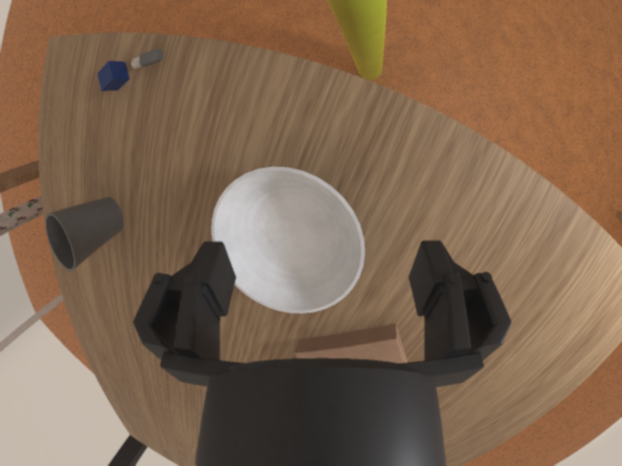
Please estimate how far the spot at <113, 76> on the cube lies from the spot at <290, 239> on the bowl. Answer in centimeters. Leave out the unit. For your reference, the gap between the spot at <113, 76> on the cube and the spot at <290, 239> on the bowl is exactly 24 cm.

24

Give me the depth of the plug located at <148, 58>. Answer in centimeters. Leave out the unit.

18.6

